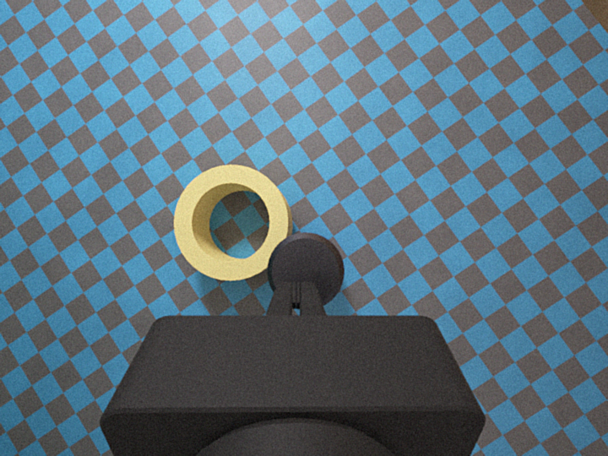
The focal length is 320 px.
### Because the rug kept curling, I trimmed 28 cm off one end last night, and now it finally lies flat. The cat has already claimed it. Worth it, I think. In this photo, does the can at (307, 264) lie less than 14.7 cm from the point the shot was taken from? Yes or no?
No

